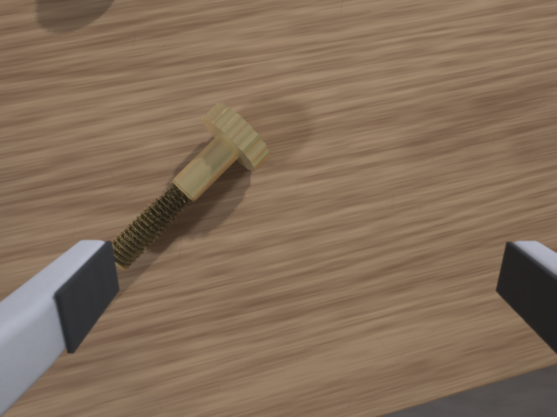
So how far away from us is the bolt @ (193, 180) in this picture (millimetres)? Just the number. 238
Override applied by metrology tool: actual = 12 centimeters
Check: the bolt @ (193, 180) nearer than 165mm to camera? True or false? True
